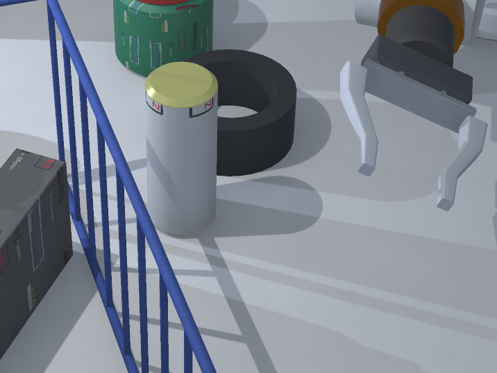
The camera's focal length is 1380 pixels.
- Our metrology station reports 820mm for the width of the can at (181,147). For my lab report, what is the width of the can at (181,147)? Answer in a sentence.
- Roughly 52mm. The 820mm figure must have the wrong number or unit.
